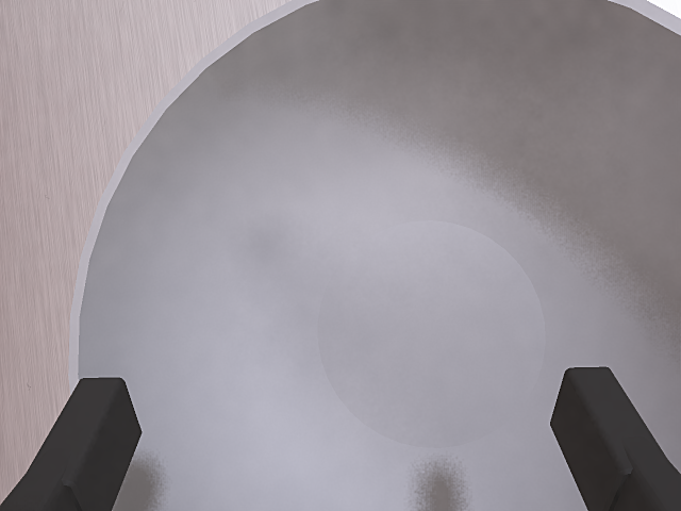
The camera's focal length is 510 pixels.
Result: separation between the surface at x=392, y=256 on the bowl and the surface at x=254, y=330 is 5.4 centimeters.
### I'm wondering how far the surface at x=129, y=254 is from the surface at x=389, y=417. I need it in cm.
9.8 centimeters

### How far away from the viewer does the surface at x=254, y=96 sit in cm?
15.2 centimeters

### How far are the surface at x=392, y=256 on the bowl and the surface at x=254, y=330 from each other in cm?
5.4 centimeters

